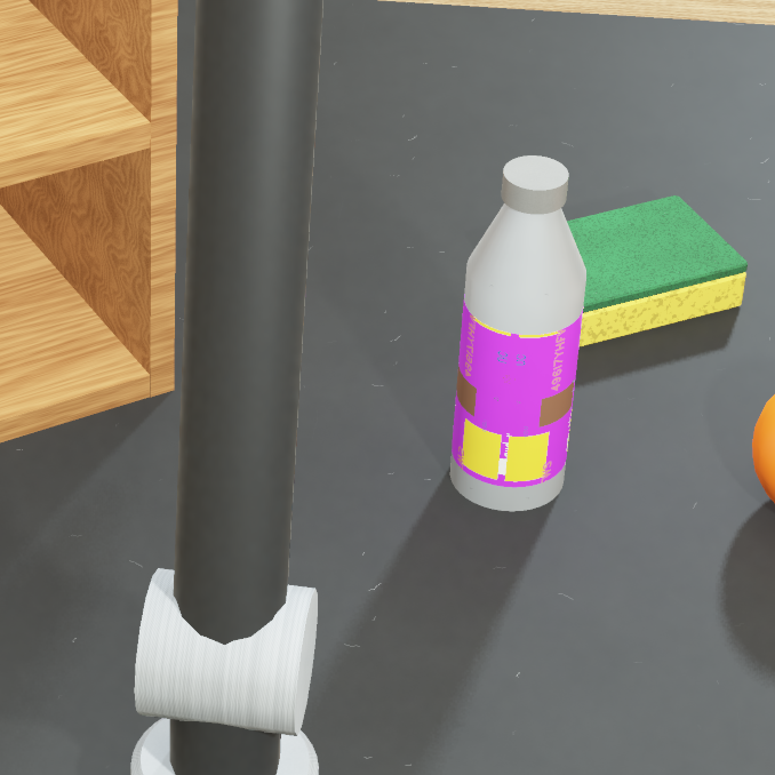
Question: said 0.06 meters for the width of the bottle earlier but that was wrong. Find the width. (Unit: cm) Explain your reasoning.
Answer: Distance ≈ 136.1 cm
Edge pixels: (462, 328), (578, 338)
Span in pixels = √((578 − 462)² + (338 − 328)²) = 116 px
Focal length ≈ 2890 px
True span = distance × span in pixels / focal length = 136.1 × 116 / 2890 = 5.5 cm
